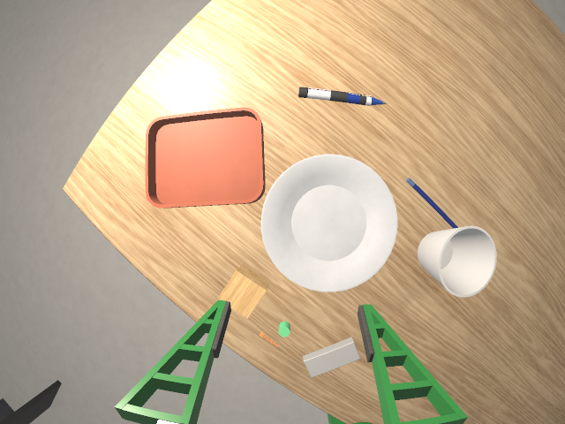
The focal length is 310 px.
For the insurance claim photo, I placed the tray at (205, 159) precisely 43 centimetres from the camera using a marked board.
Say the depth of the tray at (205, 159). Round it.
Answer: 43 centimetres.
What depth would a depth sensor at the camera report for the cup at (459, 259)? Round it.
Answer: 40 centimetres.
